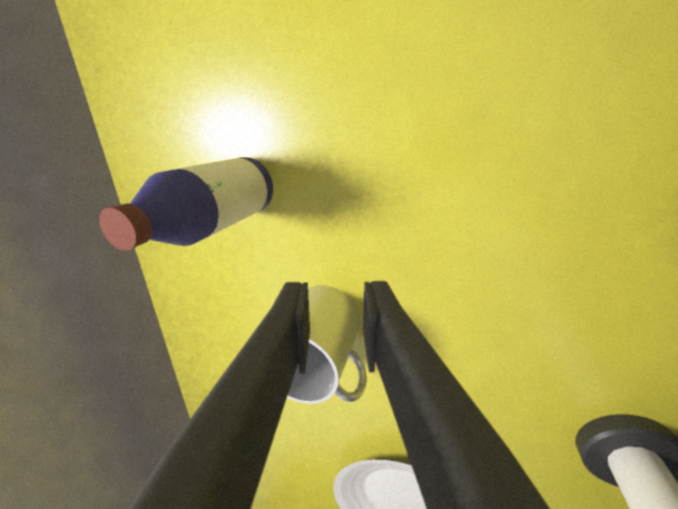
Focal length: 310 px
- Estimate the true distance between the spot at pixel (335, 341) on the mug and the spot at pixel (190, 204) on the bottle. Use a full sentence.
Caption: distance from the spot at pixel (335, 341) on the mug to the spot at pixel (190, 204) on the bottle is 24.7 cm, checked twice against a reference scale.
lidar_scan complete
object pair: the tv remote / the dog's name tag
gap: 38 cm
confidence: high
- The 3D distance between the spot at pixel (335, 341) on the mug and the spot at pixel (190, 204) on the bottle comes to 24.7 cm.
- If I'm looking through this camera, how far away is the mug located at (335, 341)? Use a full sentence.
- The mug located at (335, 341) is at a depth of 41.4 cm.
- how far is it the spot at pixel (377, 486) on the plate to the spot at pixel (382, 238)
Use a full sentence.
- Between the spot at pixel (377, 486) on the plate and the spot at pixel (382, 238), the distance is 57.3 cm.
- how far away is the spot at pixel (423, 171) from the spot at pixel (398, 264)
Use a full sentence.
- The spot at pixel (398, 264) and the spot at pixel (423, 171) are 13.8 cm apart.
